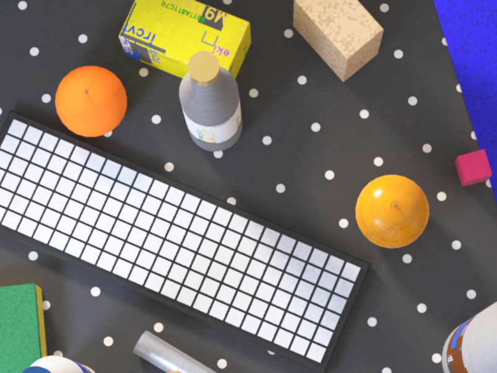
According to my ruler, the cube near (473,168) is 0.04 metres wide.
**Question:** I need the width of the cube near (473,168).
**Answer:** 0.04 metres

